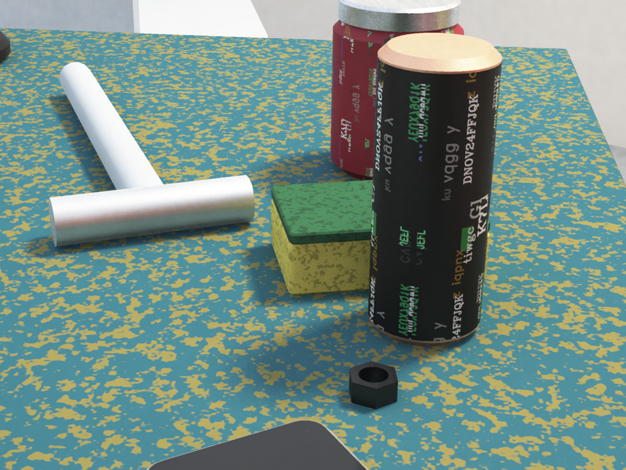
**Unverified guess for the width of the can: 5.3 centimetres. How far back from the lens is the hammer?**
62 centimetres from the camera.

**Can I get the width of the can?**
I'd estimate 5.2 centimetres.

